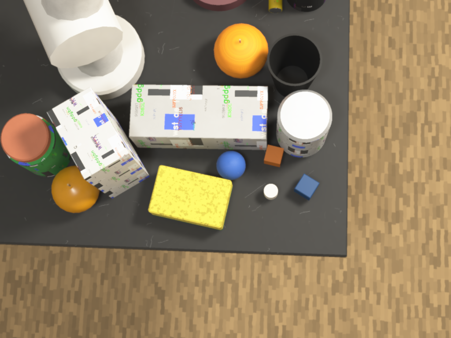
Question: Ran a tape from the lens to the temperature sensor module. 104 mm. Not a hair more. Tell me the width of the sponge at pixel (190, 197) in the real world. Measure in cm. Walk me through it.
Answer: Depth ≈ 103.7 cm
Edges: (185, 221), (196, 173)
Span in pixels = √((196 - 185)² + (221 - 173)²) = 49 px
Focal length ≈ 720 px
Actual span = depth · span in pixels / focal length = 103.7 · 49 / 720 = 7.1 cm
